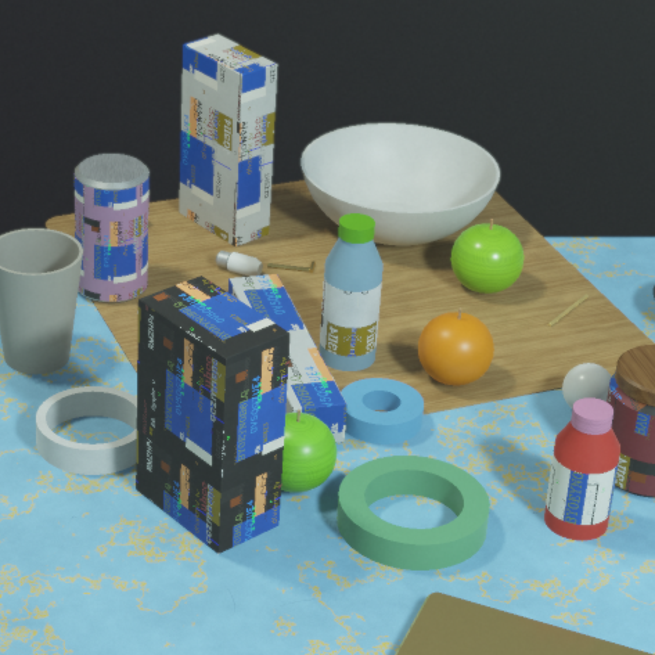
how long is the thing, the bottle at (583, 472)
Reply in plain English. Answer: The true length of the bottle at (583, 472), not its pixel size, is 0.11m.
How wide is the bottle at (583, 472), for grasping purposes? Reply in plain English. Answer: Edge to edge, the bottle at (583, 472) spans 0.05m.
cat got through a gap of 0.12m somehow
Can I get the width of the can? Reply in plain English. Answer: The true width of the can is 0.06m.
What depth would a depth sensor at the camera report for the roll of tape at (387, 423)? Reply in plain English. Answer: In camera coordinates, the roll of tape at (387, 423) has a depth of 1.61m.
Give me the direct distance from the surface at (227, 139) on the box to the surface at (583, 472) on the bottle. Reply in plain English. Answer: As the crow flies, the surface at (227, 139) on the box to the surface at (583, 472) on the bottle is 0.53m.
